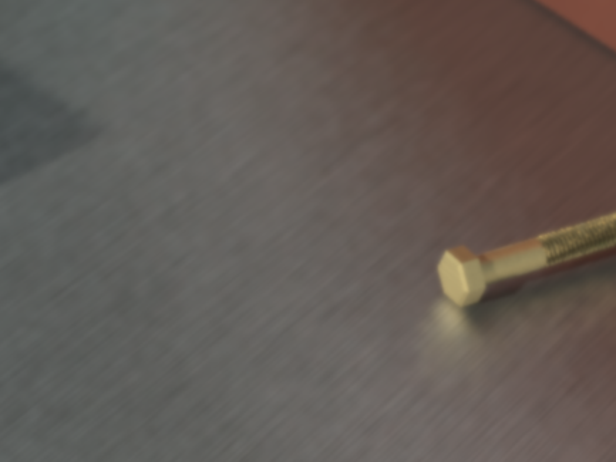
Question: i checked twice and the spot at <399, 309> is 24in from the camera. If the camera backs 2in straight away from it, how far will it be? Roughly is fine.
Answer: 26in

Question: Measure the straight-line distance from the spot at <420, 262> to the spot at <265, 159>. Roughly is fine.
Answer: 2in

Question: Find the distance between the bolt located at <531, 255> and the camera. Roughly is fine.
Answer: 24in

